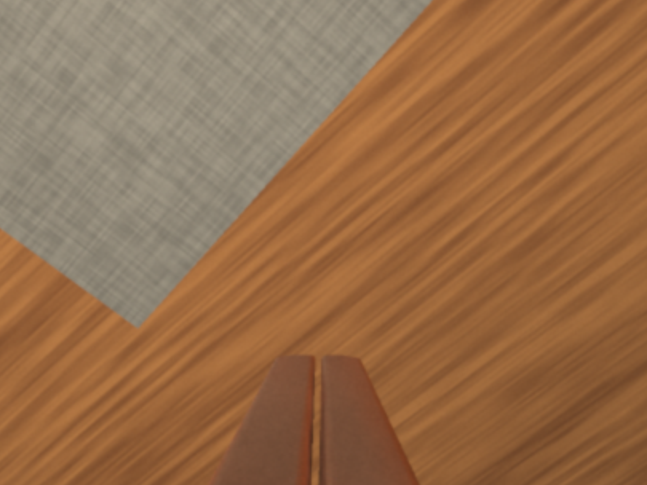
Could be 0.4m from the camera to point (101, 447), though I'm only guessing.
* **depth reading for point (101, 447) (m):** 0.345
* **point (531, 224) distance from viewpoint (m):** 0.296
